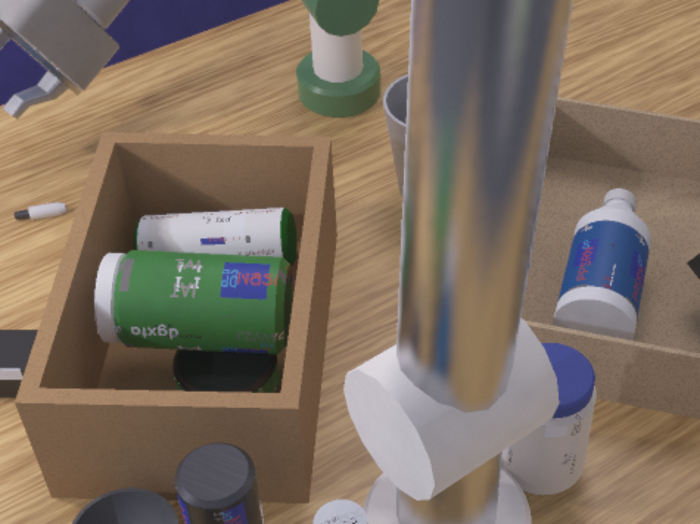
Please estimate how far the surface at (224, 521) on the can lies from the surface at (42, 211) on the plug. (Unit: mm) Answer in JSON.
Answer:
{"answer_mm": 480}
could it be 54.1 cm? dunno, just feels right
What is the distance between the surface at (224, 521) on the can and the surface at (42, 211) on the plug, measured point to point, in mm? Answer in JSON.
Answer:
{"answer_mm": 480}
